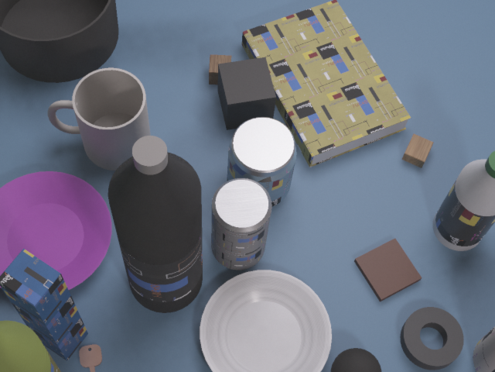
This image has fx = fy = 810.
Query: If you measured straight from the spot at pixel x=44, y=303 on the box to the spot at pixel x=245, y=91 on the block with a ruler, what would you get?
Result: approx. 0.39 m
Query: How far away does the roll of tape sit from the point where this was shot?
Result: approx. 0.94 m
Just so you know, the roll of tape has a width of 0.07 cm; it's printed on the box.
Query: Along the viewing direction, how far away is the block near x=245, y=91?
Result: approx. 1.02 m
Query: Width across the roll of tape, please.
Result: Roughly 0.07 m. The 0.07 cm figure must have the wrong number or unit.
